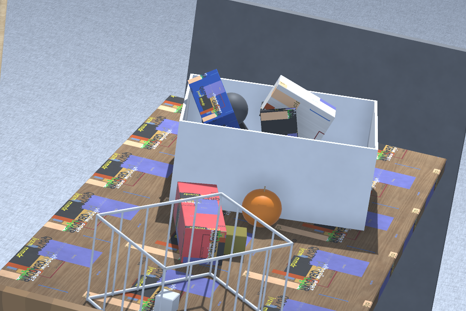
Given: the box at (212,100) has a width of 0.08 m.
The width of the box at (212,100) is 0.08 m.
